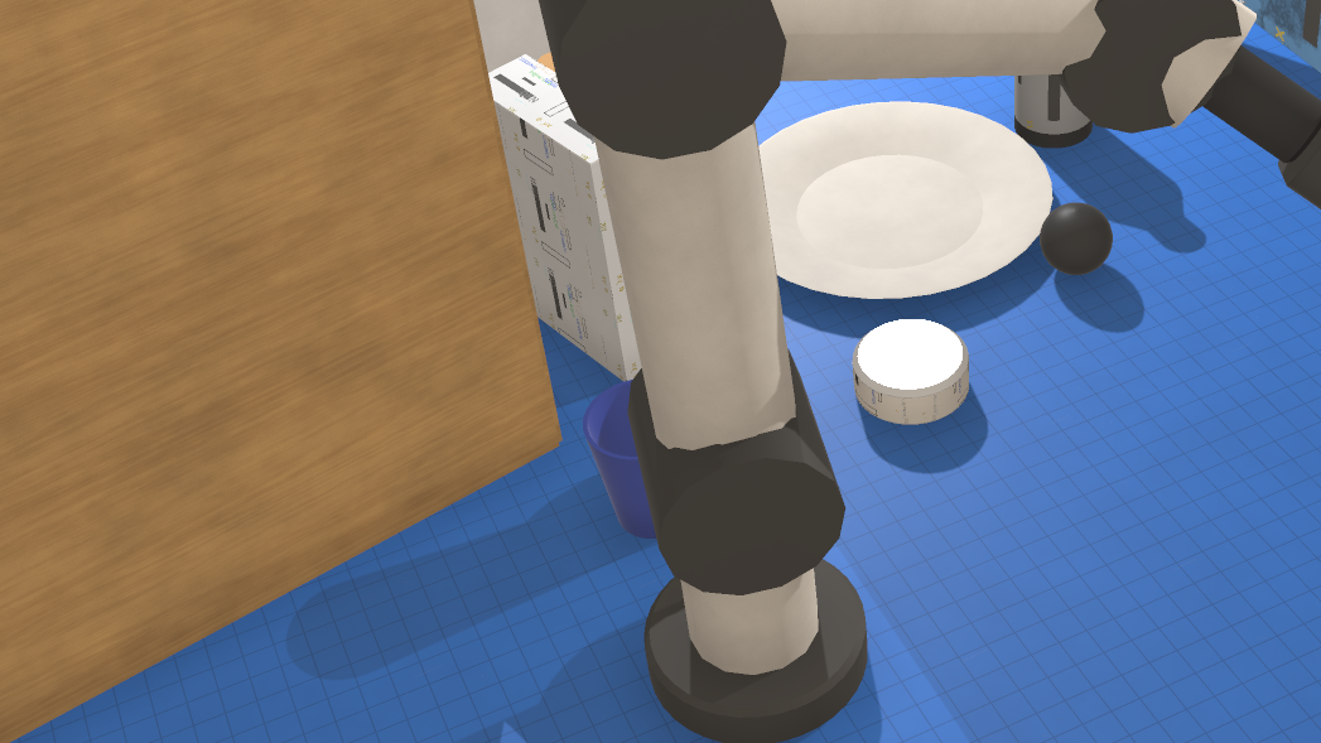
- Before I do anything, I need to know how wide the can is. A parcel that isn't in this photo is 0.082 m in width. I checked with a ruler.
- My estimate is 0.08 m.
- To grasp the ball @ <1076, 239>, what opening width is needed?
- Probably around 0.06 m.
